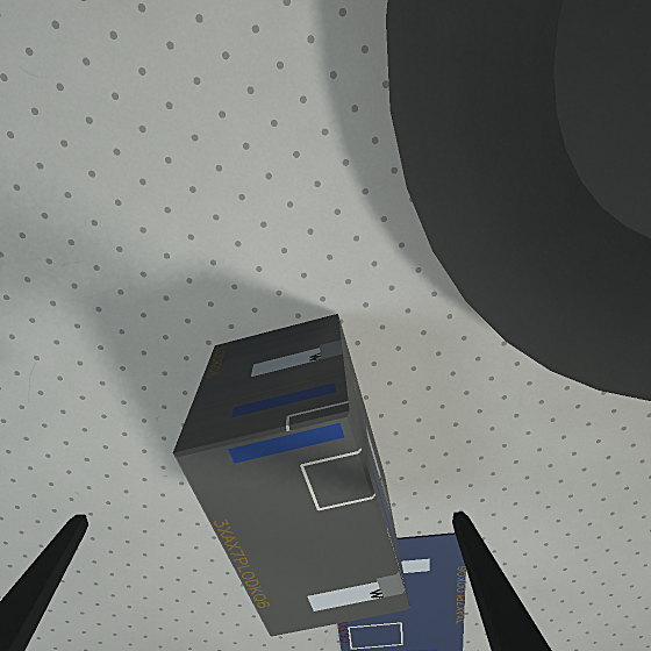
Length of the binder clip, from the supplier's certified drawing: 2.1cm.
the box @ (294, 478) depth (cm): 10.3
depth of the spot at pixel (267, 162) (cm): 12.2
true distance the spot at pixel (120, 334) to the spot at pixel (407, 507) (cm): 11.7
